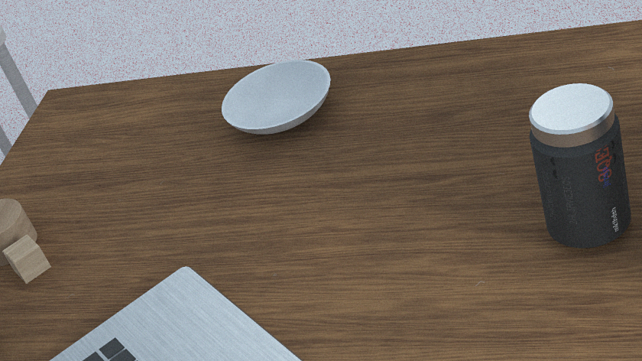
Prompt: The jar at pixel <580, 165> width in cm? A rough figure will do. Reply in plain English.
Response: For the jar at pixel <580, 165>, the width is 6 cm.

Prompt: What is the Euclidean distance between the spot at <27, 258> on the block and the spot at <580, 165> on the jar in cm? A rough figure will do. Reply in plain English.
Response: Straight-line distance, the spot at <27, 258> on the block to the spot at <580, 165> on the jar: 48 cm.

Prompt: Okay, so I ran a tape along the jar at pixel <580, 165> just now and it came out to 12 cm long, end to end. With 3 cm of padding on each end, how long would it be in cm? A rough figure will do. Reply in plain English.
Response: Going by the figure you gave, it's 18 cm.

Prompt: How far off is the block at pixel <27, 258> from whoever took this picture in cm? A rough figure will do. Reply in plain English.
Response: The block at pixel <27, 258> is at a depth of 103 cm.

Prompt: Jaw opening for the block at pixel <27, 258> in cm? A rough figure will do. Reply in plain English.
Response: The block at pixel <27, 258> measures 3 cm across.

